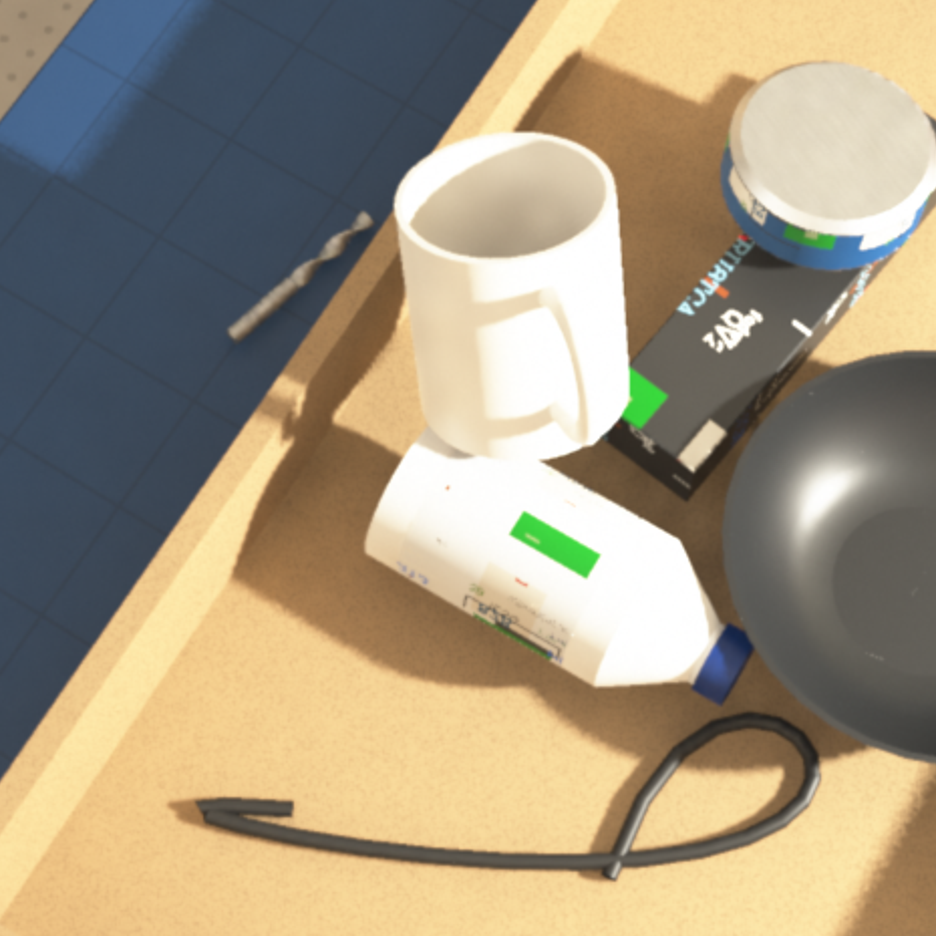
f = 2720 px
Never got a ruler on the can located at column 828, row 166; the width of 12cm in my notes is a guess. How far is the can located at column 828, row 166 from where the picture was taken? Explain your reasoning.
Real size ≈ 8.3 cm
Opposite edges: (727, 140), (928, 190)
Size in pixels = √((928 - 727)² + (190 - 140)²) = 207 px
Depth = focal length × real size / size in pixels = 2720 × 8.3 / 207 = 109.1 cm
